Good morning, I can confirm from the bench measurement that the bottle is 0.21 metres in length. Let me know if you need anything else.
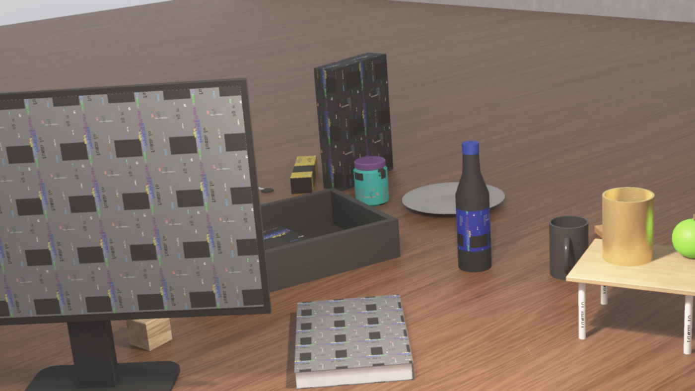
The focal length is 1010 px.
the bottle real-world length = 0.21 metres
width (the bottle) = 0.05 metres
